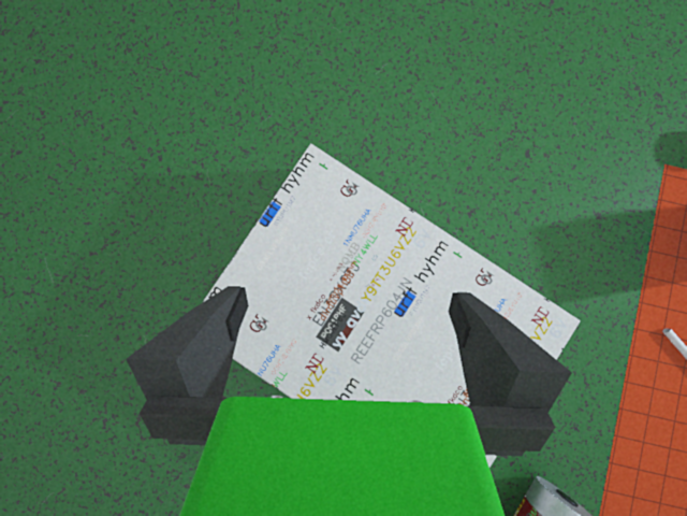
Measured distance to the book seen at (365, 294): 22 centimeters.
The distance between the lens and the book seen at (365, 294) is 22 centimeters.
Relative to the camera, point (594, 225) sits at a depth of 27 centimeters.
